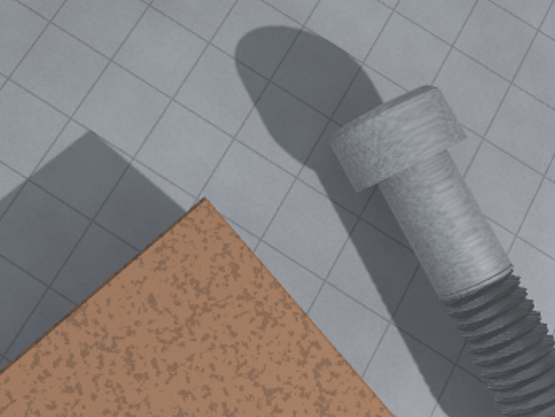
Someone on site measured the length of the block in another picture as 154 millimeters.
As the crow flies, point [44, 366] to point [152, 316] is 26 millimeters.
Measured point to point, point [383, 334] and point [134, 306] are 73 millimeters apart.
